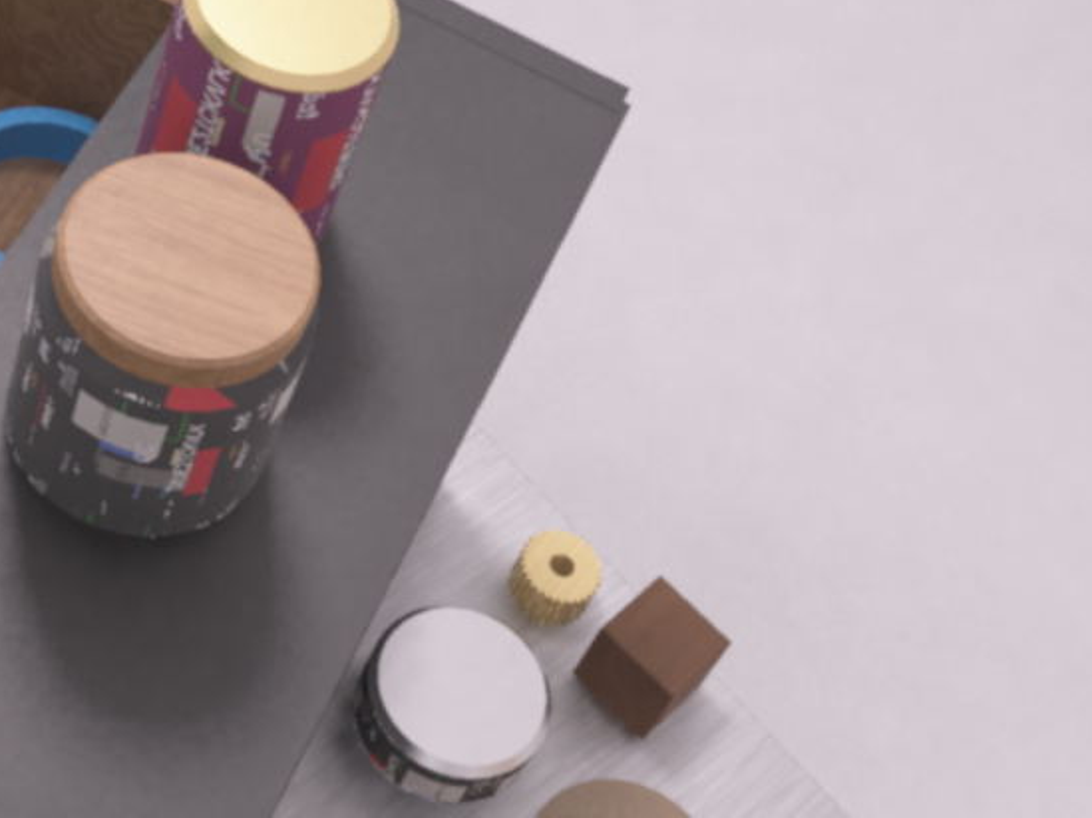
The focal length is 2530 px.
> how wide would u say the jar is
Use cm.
8.6 centimetres, roughly.
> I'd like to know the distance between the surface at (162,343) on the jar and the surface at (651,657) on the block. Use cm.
That's roughly 46.3 centimetres.
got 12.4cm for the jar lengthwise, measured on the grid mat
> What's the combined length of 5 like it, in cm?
It works out to 62 centimetres.
